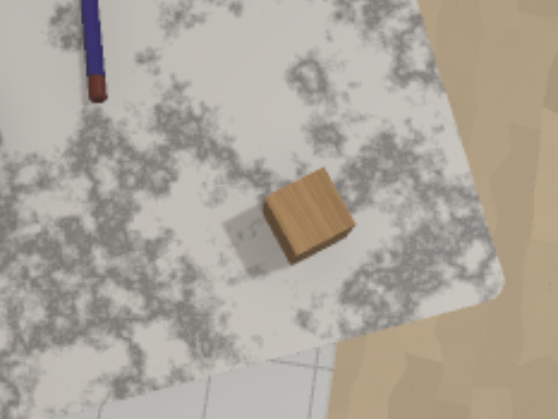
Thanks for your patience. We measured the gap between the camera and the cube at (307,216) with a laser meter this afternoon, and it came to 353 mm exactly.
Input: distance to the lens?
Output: 353 mm
